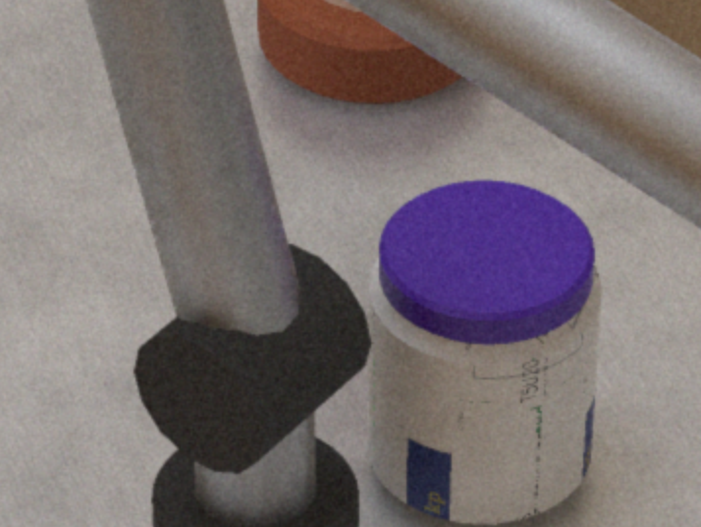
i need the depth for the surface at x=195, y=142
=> 1.24 meters
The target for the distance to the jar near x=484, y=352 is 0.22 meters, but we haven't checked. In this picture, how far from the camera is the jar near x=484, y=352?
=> 1.32 meters
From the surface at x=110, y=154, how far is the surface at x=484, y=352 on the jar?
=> 0.28 meters
